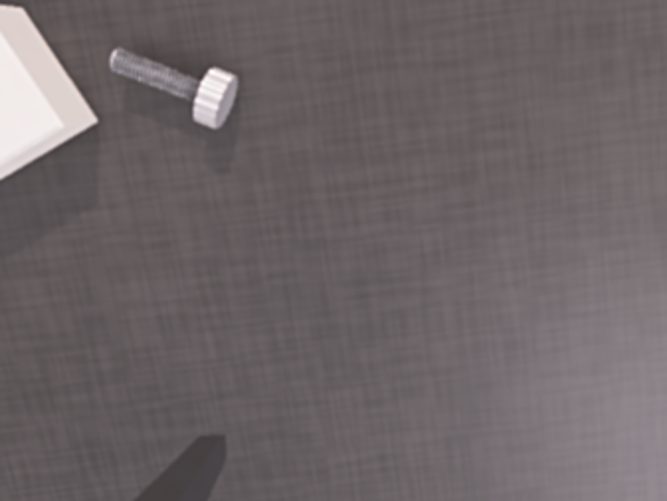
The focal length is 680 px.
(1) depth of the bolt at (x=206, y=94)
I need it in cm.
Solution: 14cm
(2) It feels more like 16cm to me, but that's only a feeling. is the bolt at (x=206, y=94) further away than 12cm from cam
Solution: Yep
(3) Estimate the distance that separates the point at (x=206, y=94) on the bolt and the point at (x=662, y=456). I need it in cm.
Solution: 14cm
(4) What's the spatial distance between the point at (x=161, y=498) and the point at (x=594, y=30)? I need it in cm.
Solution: 12cm
